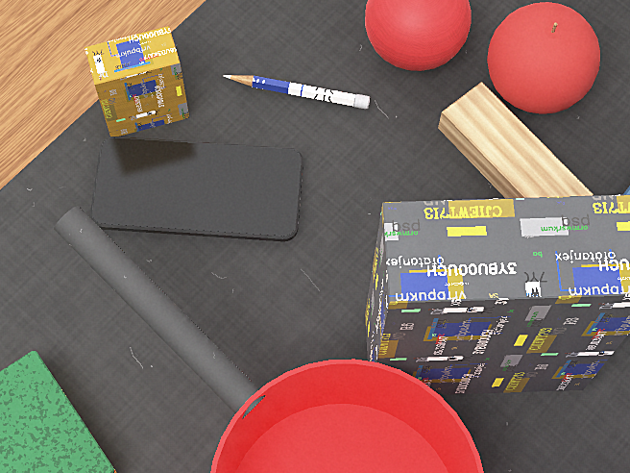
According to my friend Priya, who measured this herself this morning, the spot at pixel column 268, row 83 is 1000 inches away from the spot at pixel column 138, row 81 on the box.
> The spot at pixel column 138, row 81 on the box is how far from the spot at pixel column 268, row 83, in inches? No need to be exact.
I think there's been a mix-up: it looks like 5 inches, not 1000 inches.
